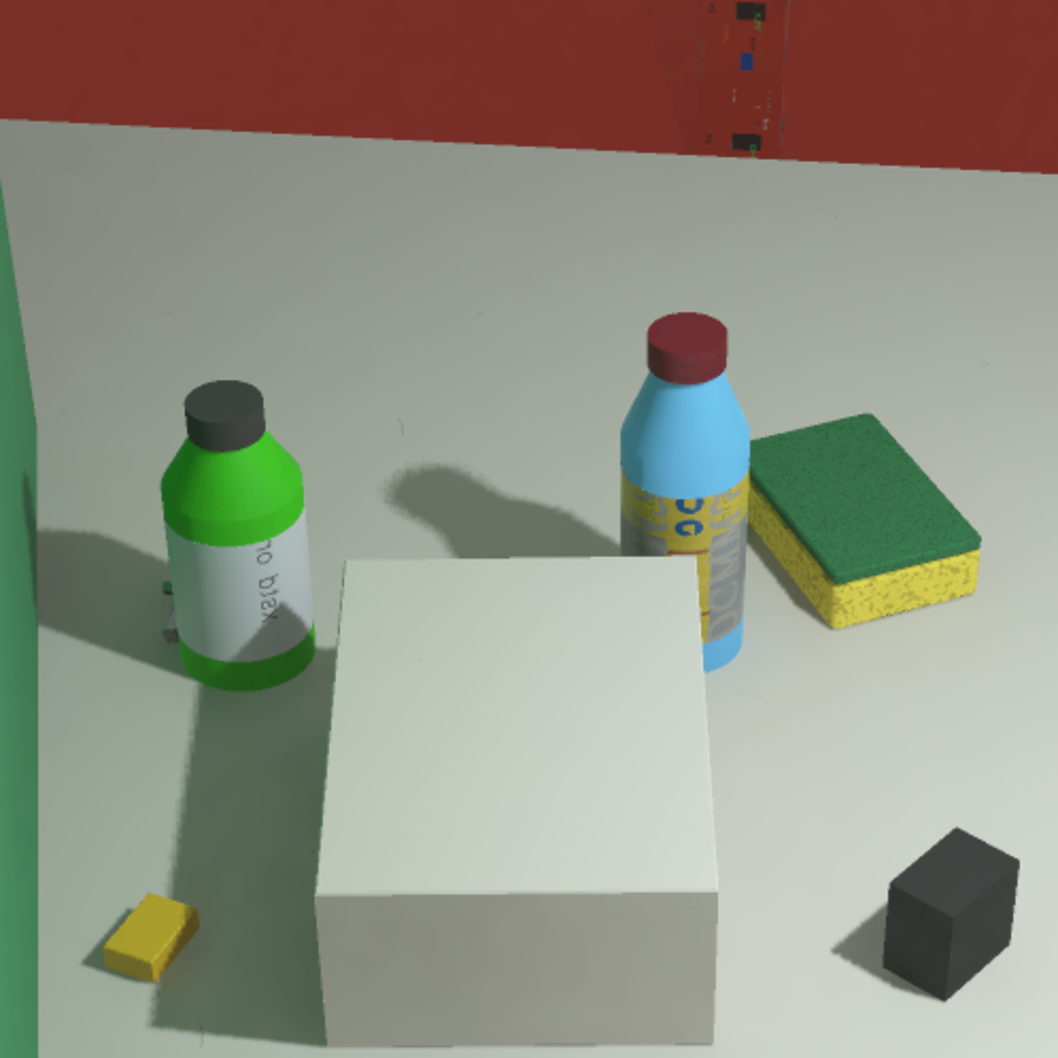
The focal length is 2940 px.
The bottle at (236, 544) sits 1125 mm from the camera.
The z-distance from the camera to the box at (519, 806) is 1001 mm.
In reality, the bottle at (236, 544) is 55 mm wide.
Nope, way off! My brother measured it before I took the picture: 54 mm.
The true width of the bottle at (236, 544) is 54 mm.
